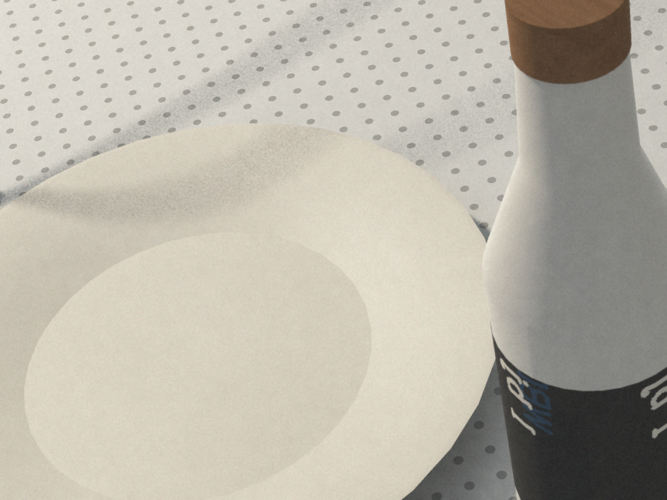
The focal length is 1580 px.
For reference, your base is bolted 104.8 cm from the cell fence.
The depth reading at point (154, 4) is 81.6 cm.
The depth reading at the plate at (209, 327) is 64.1 cm.
